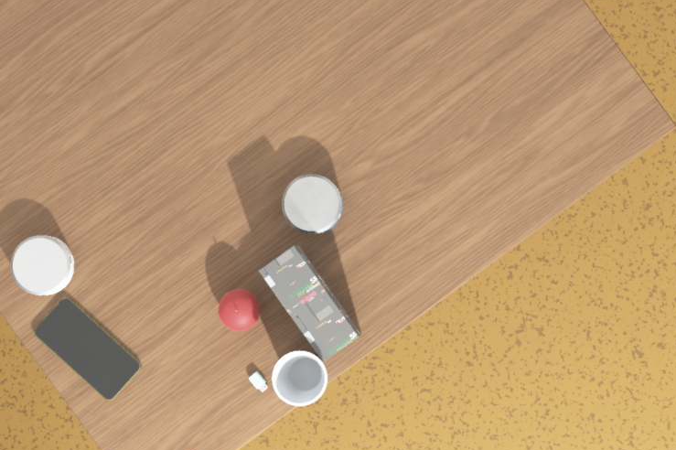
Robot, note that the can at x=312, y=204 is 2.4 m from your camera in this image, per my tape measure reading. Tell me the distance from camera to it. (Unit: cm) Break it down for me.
Distance from the camera = 240.0 cm (given)
No estimate is needed, so the answer is 240.0 cm.
